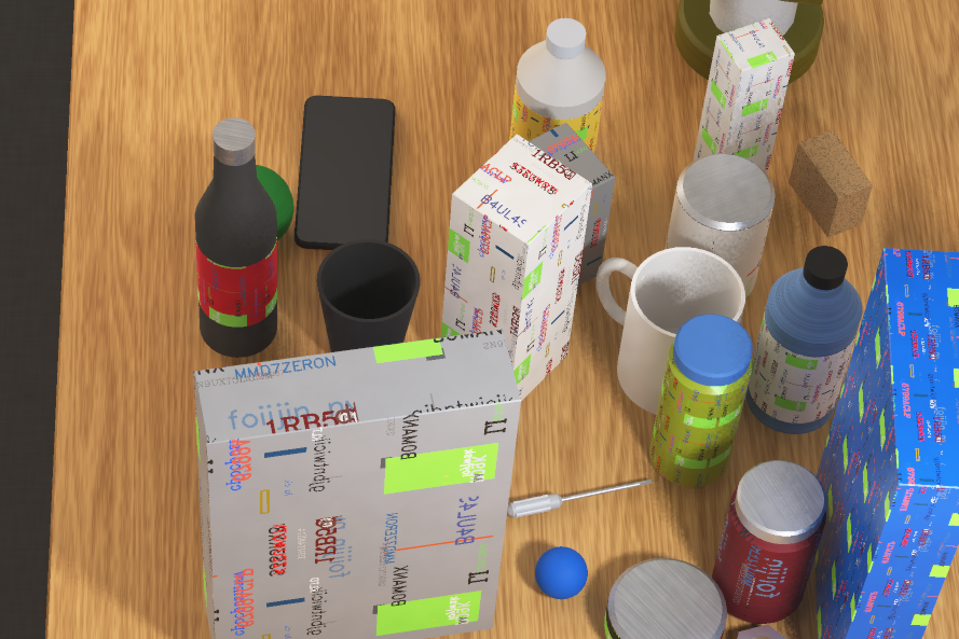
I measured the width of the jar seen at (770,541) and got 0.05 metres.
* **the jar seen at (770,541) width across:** 0.05 metres
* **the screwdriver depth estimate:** 1.57 metres
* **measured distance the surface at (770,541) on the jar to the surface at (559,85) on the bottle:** 0.32 metres
